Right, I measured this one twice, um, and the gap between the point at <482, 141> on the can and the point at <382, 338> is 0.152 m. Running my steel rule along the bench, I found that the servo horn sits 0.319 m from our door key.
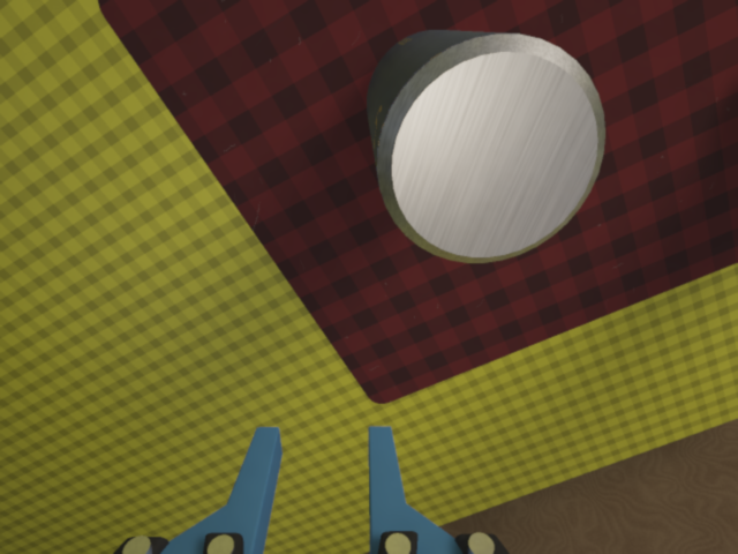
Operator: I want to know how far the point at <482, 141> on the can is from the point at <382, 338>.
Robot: 0.152 m
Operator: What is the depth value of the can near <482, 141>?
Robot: 0.096 m
